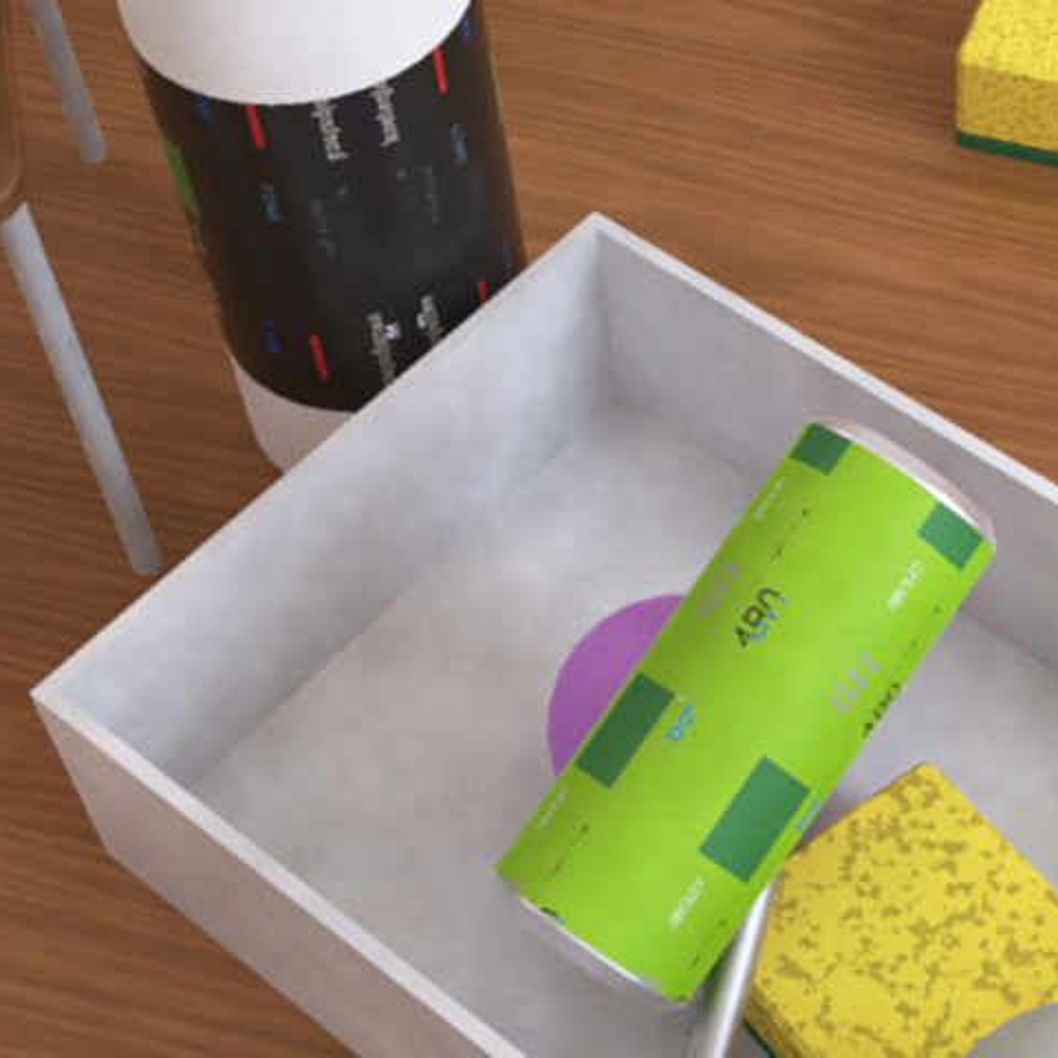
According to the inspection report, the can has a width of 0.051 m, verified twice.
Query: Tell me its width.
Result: 0.051 m
